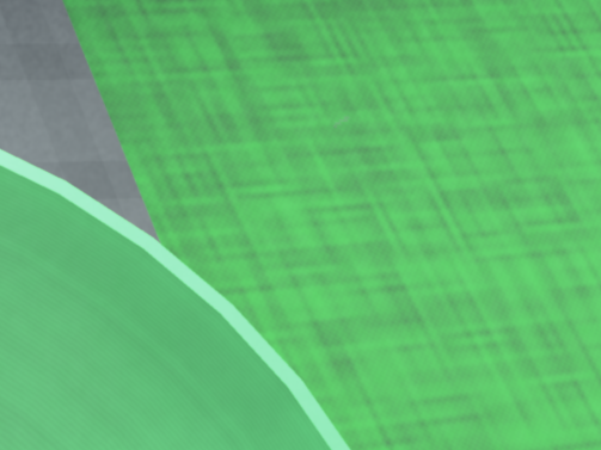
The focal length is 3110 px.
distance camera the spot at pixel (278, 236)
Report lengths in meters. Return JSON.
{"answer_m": 0.552}
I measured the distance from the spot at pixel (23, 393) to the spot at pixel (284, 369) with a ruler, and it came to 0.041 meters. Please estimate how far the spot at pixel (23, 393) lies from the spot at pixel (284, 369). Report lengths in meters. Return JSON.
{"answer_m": 0.041}
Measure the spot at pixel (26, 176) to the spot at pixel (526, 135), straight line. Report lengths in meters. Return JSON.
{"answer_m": 0.149}
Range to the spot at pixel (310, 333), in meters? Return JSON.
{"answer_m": 0.536}
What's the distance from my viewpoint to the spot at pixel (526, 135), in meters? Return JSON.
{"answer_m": 0.592}
